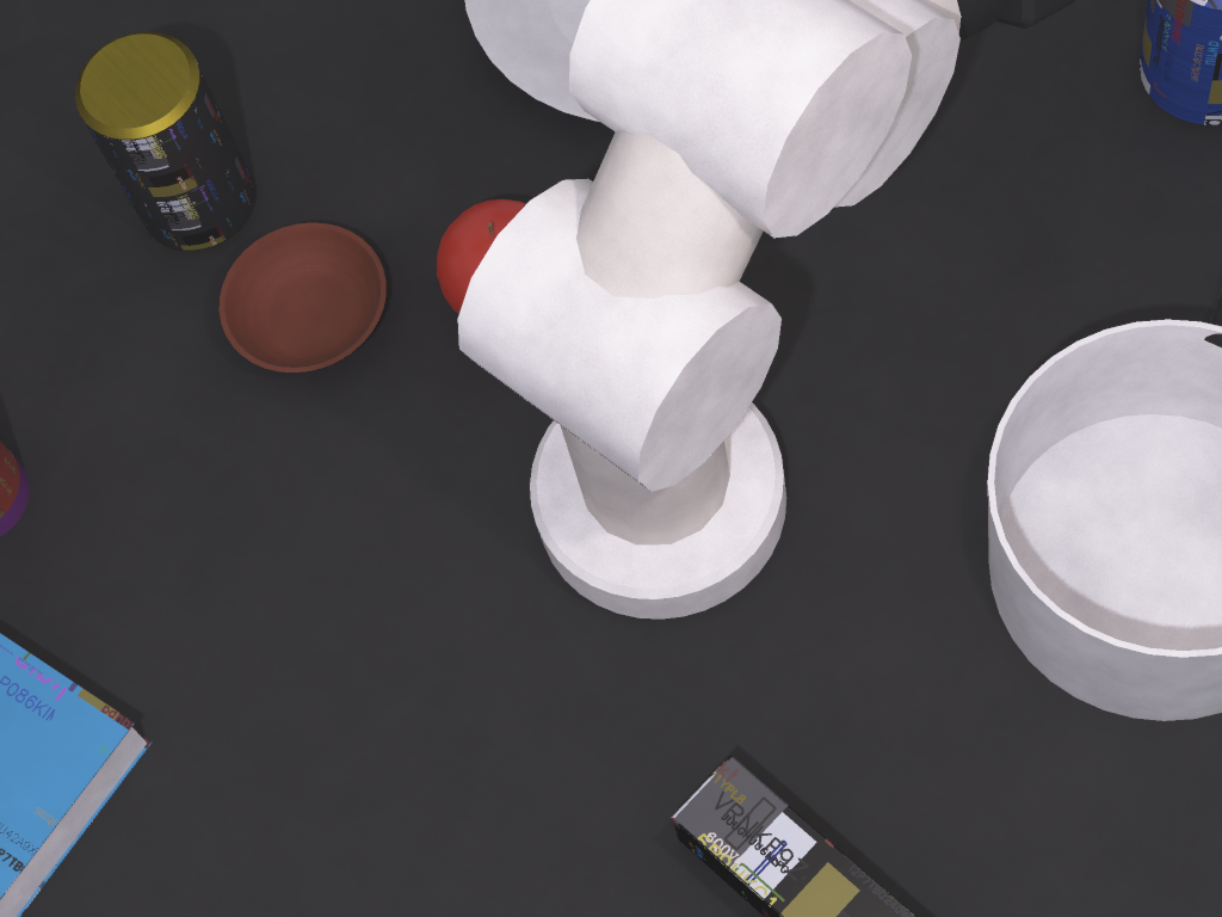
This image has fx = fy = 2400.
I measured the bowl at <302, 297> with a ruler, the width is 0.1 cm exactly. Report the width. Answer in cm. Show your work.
0.1 cm can't be right, so I'll go by the picture.
Distance from the camera: about 128.7 cm
Edges: (220, 297), (384, 297)
Apparent span = 384 - 220 = 164 px
True span = distance from the camera * apparent span / focal length = 128.7 * 164 / 2400 = 8.8 cm
